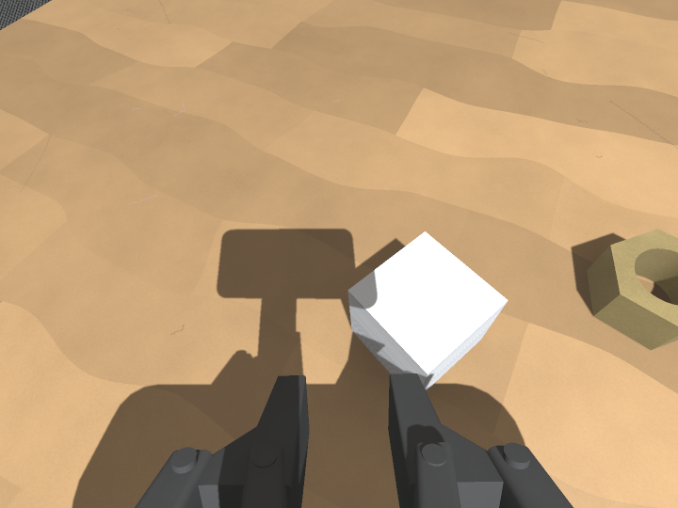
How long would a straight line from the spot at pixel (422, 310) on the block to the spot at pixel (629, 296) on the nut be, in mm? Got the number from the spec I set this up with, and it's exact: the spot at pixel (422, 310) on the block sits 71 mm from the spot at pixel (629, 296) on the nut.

71 mm.

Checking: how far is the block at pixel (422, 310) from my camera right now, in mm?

111 mm.

